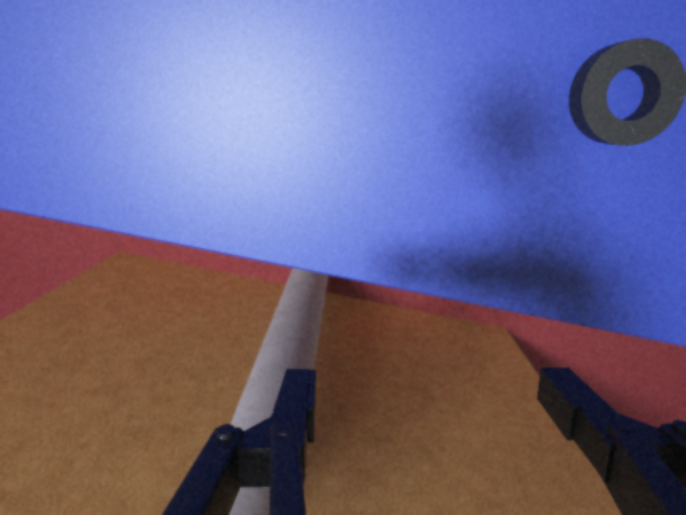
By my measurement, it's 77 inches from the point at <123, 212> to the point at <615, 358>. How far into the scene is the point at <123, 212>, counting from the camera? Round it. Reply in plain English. It's 19 inches away.
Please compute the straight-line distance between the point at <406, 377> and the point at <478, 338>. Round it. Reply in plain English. Straight line: 19 inches.
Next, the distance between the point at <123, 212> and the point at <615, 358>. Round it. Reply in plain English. Using the given value, 77 inches.
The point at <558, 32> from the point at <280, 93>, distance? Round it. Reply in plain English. Straight line: 10 inches.
